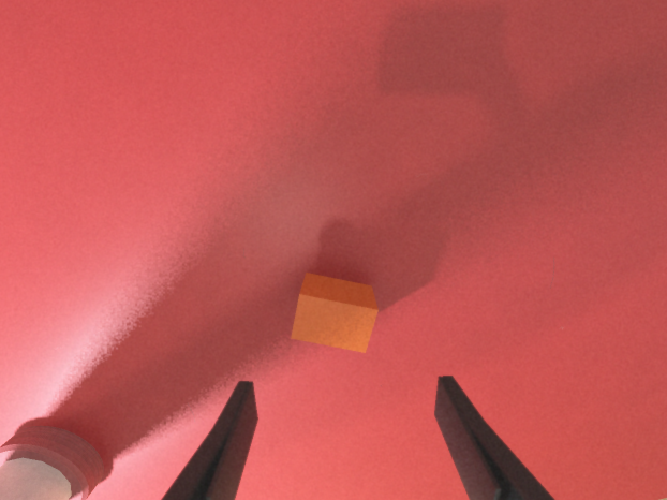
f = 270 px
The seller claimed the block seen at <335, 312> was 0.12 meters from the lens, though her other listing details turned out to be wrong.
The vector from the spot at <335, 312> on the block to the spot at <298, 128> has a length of 0.118 meters.
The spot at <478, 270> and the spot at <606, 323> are 0.112 meters apart.
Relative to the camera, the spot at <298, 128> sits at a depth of 0.166 meters.
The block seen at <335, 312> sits 0.166 meters from the camera.
